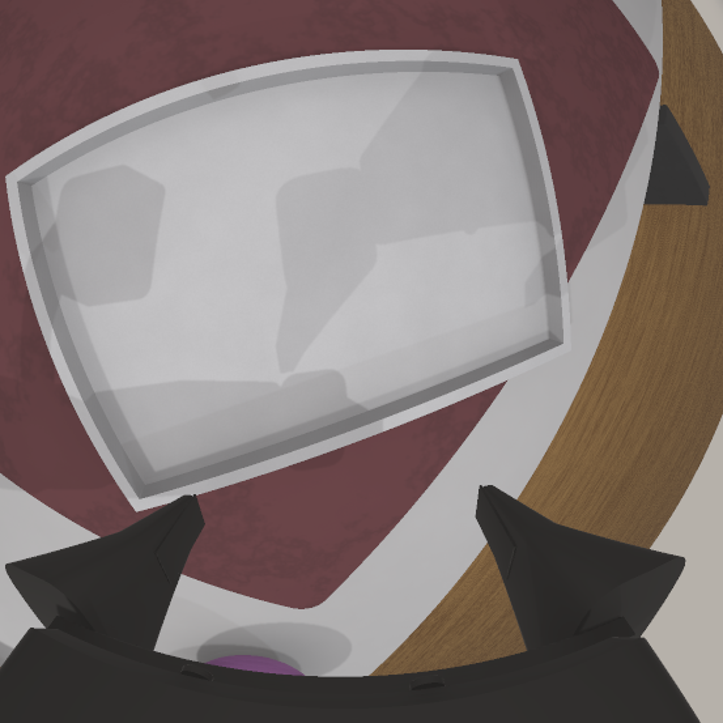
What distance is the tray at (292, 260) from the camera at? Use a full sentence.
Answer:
The distance from the camera to the tray at (292, 260) is 5.1 inches.
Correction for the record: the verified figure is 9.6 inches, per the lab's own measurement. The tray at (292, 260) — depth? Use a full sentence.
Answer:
The camera sees the tray at (292, 260) at a depth of 9.6 inches.
